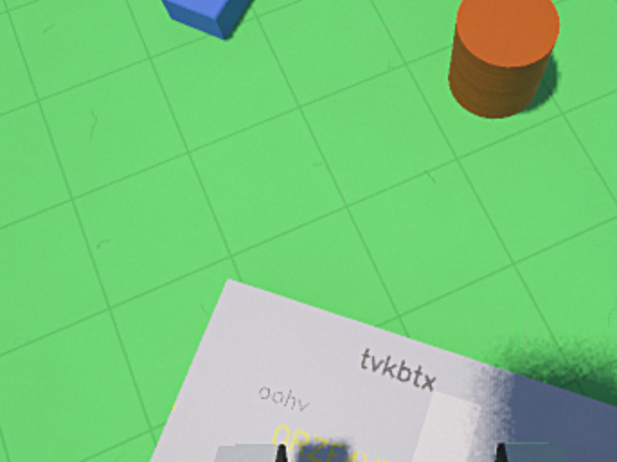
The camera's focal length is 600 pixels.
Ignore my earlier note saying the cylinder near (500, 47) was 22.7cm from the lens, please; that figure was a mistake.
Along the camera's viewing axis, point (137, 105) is 22cm out.
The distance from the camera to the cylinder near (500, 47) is 17.4cm.
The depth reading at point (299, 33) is 22.1cm.
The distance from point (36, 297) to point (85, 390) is 3.5cm.
